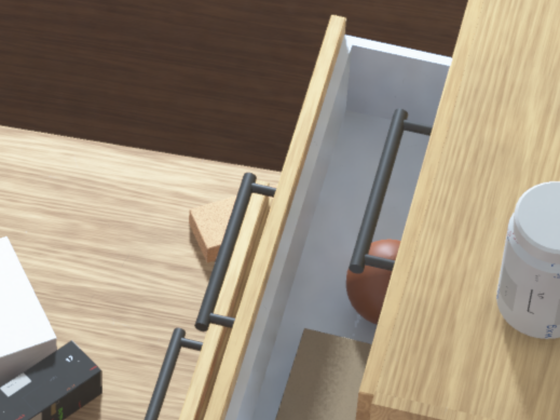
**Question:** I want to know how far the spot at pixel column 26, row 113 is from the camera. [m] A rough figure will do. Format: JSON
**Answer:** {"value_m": 3.3}

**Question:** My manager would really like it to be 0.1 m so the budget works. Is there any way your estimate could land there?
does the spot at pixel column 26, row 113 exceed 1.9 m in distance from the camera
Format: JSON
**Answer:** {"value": true}

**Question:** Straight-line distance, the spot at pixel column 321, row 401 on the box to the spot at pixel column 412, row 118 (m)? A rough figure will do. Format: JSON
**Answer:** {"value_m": 0.3}

